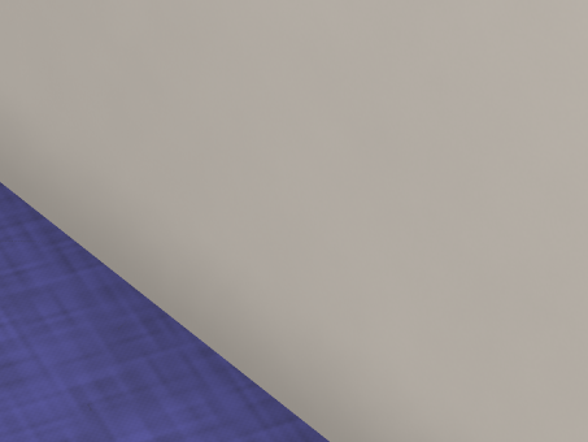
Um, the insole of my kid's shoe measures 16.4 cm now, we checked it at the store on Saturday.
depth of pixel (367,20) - 49.4 cm
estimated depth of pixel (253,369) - 58.8 cm
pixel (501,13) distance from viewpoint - 45.9 cm
